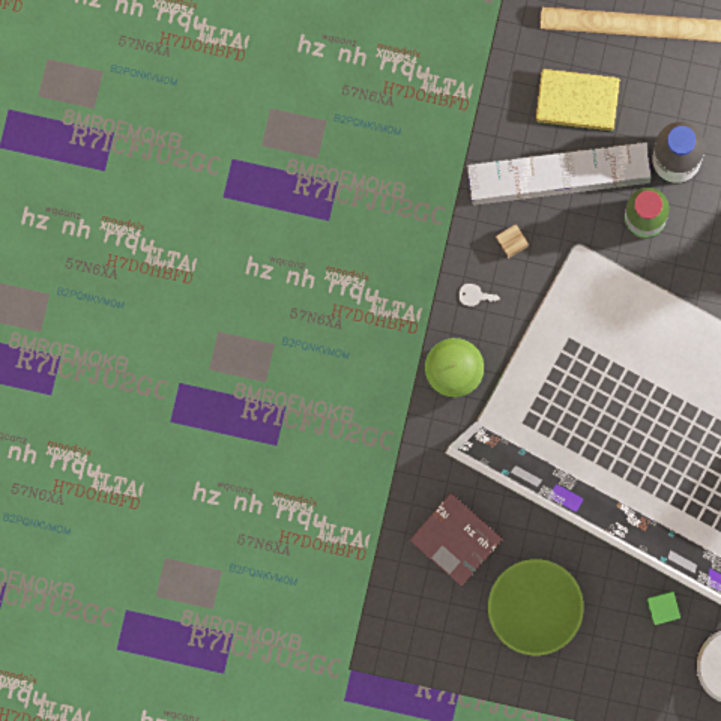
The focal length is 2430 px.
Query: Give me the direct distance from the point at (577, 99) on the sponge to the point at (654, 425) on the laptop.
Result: 0.38 m
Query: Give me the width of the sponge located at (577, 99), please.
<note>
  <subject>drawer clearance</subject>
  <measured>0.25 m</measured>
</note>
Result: 0.09 m
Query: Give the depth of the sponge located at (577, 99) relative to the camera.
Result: 2.76 m
